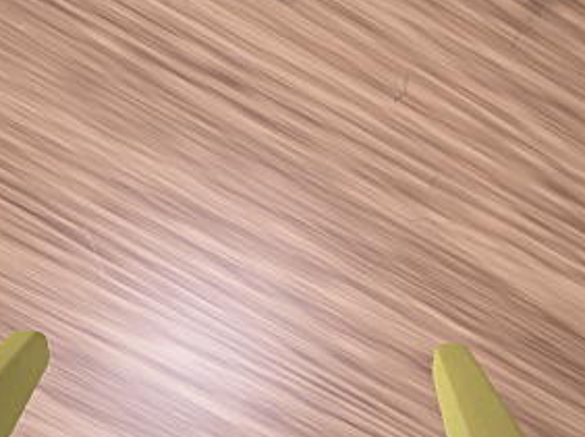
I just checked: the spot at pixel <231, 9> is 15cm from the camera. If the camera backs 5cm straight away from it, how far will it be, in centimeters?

20

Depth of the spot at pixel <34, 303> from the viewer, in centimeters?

17.5

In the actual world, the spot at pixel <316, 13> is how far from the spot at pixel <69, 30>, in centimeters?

6.2

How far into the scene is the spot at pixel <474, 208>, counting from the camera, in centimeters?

15.8

